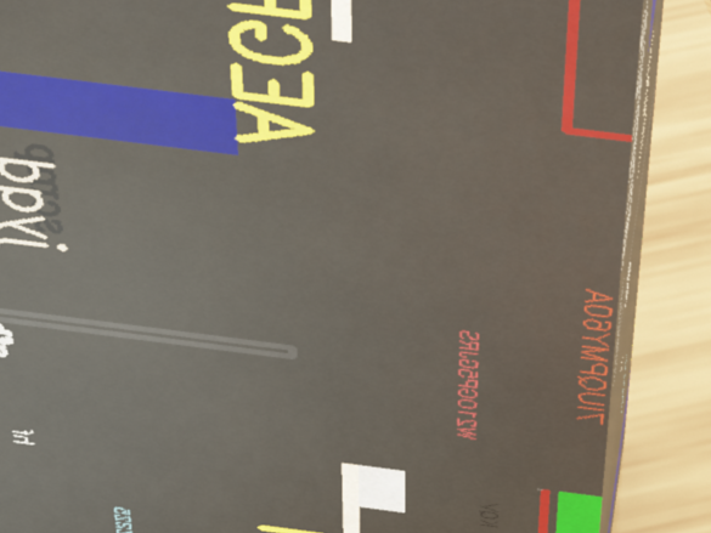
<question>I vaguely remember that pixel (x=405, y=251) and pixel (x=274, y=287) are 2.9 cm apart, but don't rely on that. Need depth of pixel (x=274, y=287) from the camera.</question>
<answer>~50.3 cm</answer>
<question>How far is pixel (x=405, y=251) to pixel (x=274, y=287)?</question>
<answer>~2.2 cm</answer>
